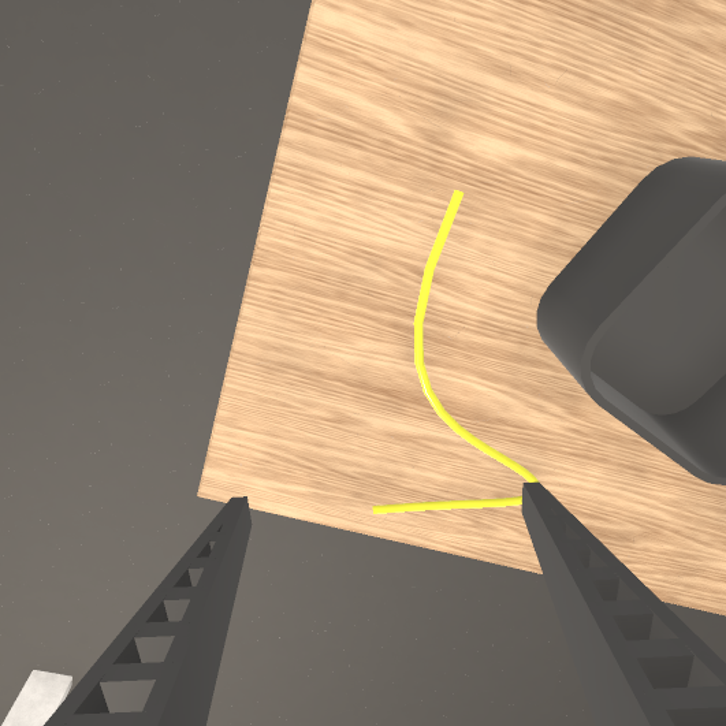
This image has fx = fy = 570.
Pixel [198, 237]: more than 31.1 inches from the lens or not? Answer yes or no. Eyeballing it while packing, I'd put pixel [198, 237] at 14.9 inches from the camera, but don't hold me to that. yes
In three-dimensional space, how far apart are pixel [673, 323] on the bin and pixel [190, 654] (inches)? 14.3
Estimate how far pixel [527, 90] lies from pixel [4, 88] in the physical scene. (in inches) 41
